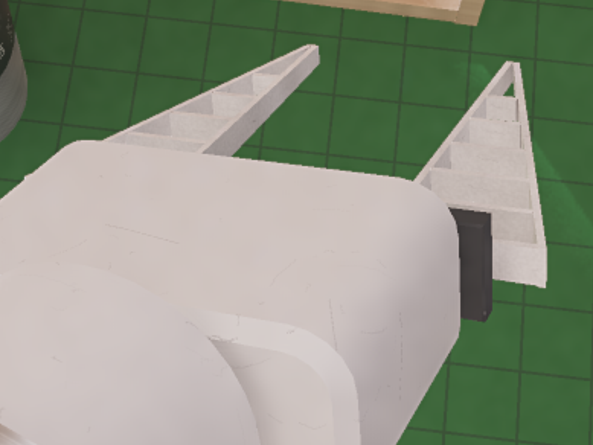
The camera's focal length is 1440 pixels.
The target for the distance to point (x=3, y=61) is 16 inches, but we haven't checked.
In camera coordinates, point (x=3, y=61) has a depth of 20 inches.
